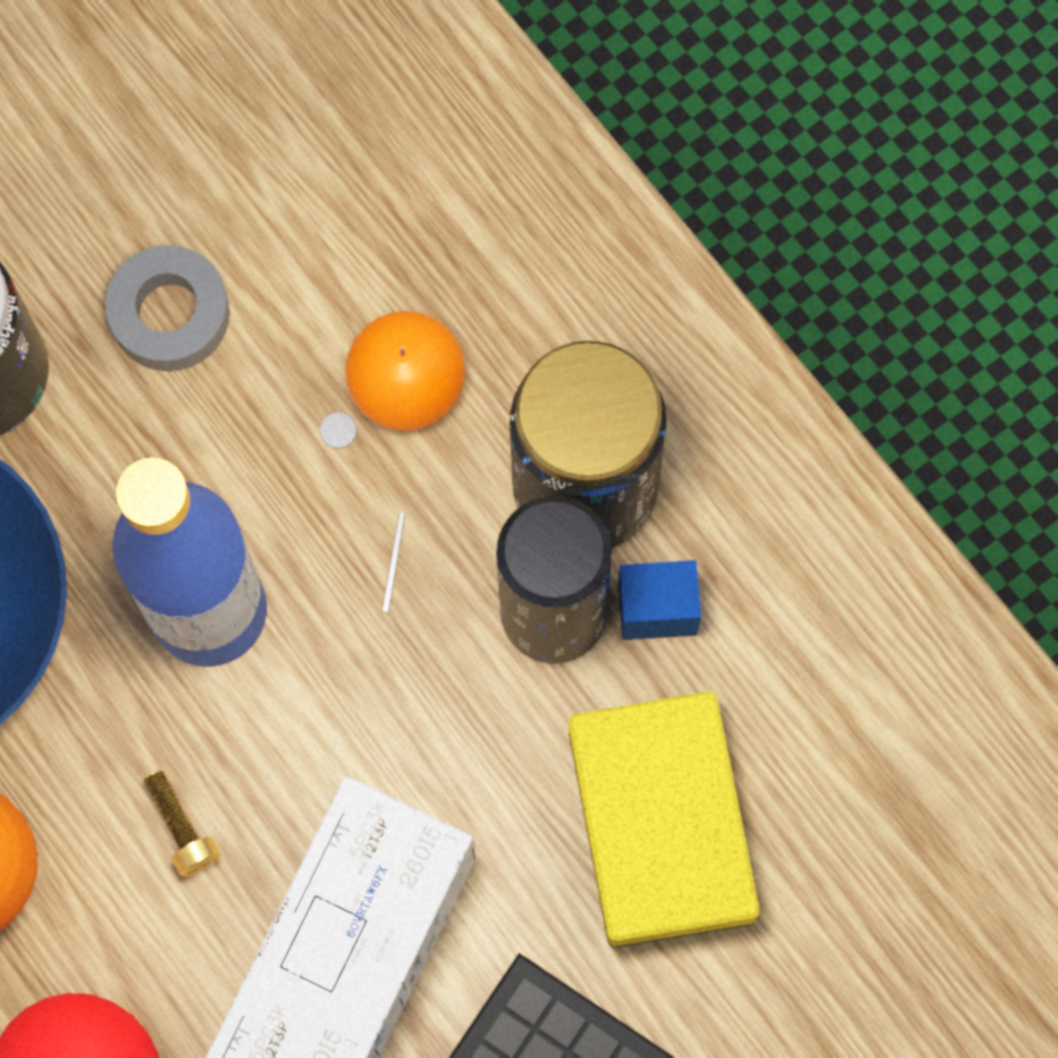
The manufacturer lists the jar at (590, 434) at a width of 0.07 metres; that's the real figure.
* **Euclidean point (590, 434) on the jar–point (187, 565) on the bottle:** 0.19 metres
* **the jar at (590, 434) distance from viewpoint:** 1.35 metres
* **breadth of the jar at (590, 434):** 0.07 metres
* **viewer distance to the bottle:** 1.32 metres
